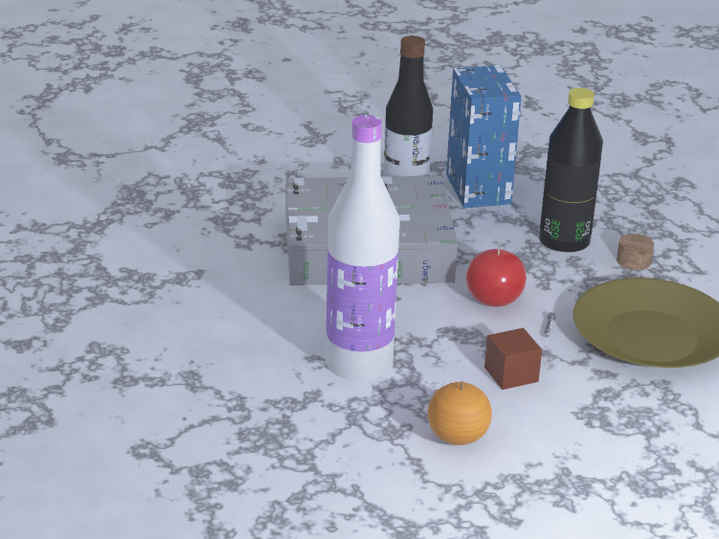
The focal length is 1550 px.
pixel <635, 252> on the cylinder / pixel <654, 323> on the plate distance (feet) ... 0.4
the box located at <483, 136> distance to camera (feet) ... 6.5
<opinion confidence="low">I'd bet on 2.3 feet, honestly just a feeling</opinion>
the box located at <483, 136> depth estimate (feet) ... 6.5
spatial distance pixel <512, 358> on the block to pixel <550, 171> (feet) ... 1.1
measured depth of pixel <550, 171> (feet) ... 6.3
